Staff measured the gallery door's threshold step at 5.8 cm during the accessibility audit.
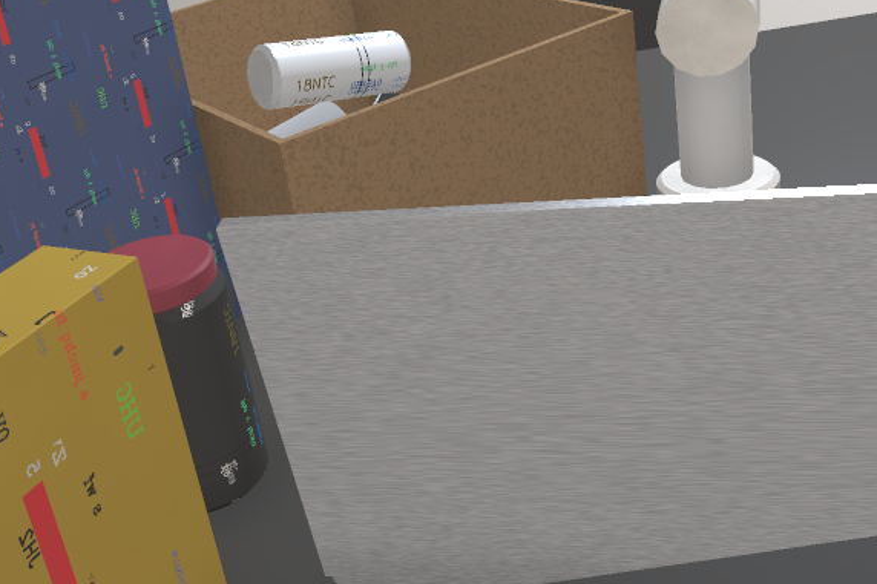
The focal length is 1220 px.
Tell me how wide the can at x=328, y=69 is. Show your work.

Distance from the camera ~ 100.7 cm
Endpoints: (325, 39), (333, 99)
Apparent size = sqrt((333 - 325)**2 + (99 - 39)**2) = 61 px
Actual size = distance from the camera * apparent size / focal length = 100.7 * 61 / 1220 = 5.0 cm
